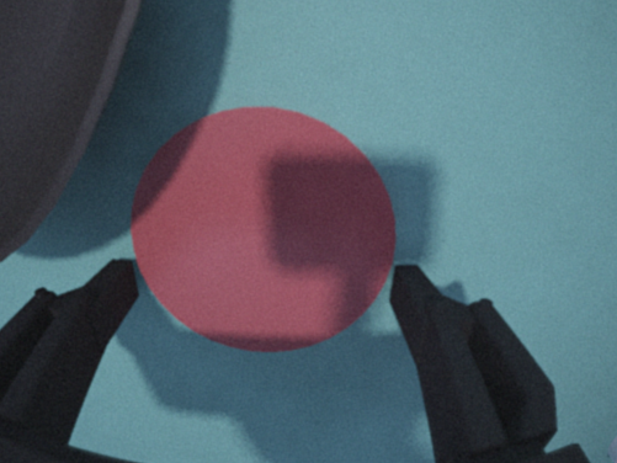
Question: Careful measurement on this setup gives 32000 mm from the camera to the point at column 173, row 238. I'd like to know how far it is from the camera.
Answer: That 32000 mm doesn't fit this picture. I'd estimate 115 mm.

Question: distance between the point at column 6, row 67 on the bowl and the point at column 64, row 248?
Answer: 76 mm

